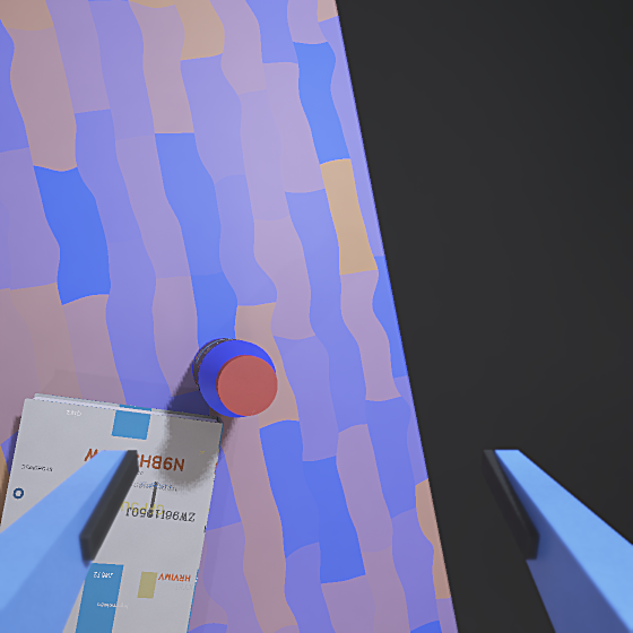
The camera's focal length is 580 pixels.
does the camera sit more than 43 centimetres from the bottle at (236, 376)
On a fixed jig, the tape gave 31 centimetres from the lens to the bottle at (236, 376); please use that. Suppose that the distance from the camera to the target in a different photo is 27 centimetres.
no

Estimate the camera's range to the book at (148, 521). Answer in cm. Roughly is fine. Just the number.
40

